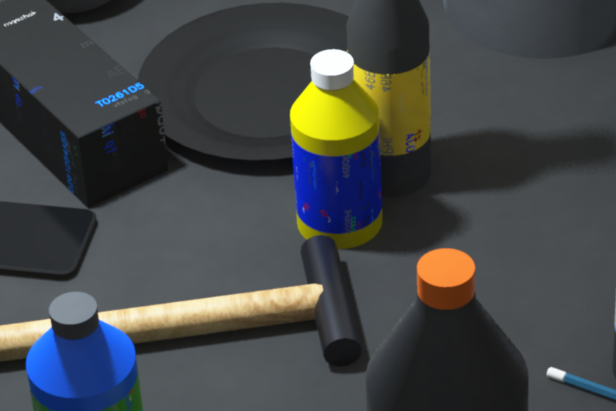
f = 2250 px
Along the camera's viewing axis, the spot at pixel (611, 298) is 1.6m out.
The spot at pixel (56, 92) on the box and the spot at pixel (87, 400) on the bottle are 0.36m apart.
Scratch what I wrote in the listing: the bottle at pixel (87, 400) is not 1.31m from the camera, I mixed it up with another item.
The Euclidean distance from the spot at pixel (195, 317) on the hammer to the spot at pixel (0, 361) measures 0.14m.
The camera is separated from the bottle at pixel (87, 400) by 1.41m.
